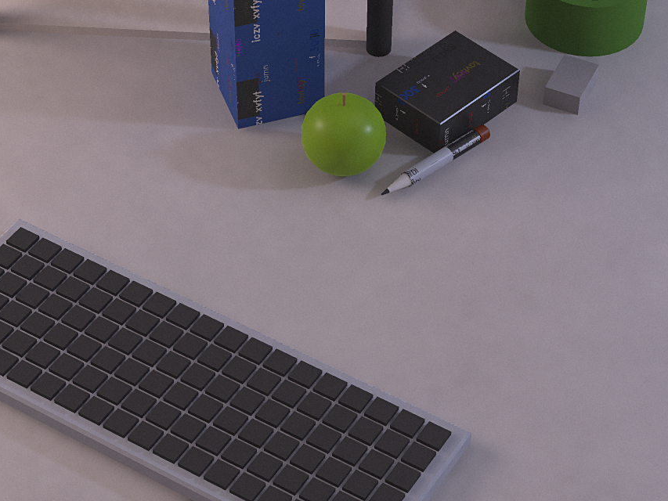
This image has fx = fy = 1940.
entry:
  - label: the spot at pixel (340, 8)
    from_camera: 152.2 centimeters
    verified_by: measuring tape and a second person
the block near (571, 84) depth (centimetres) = 144.5
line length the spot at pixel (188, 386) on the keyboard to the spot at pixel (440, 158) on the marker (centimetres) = 27.7
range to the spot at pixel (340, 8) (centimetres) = 152.2
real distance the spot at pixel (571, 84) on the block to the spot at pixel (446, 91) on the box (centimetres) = 9.9
